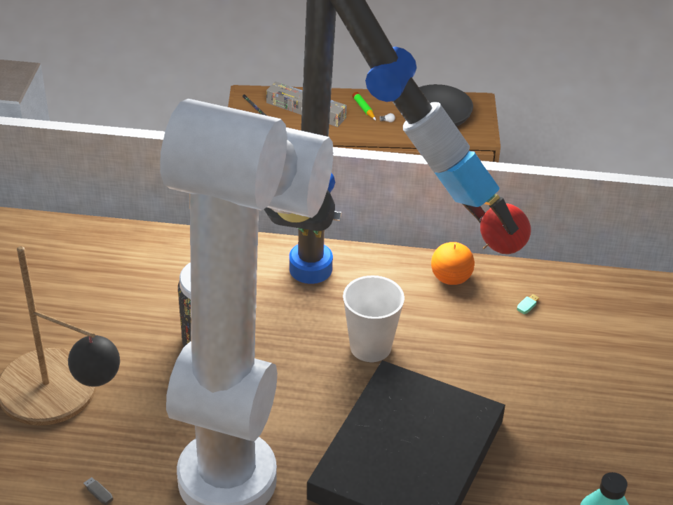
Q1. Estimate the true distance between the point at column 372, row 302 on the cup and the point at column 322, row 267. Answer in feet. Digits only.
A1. 0.4

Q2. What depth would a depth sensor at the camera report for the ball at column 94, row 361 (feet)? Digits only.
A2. 5.4

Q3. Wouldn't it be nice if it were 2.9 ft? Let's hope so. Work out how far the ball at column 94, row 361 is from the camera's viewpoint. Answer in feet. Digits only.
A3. 5.4

